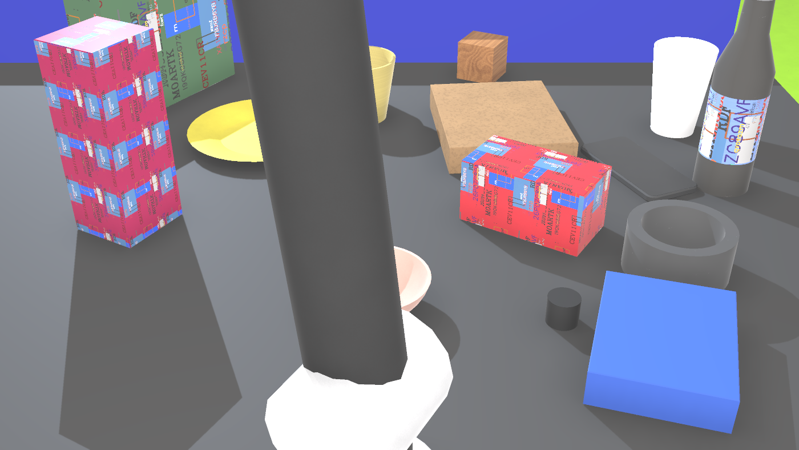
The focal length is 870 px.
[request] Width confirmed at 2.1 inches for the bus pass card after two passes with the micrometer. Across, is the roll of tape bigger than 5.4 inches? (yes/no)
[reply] no
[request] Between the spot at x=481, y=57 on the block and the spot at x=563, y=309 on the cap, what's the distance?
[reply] 22 inches
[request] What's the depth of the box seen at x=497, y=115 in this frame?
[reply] 41.7 inches
